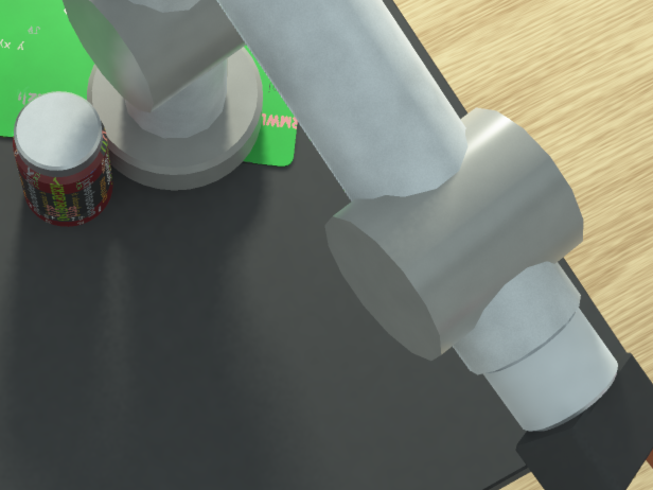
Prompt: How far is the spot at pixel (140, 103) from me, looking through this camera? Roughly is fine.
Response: That's 118 cm.

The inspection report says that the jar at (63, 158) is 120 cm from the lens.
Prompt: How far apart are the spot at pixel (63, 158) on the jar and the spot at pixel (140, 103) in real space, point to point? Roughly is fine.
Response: It comes to 7 cm.

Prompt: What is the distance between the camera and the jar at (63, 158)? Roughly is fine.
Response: Depth: 120 cm.

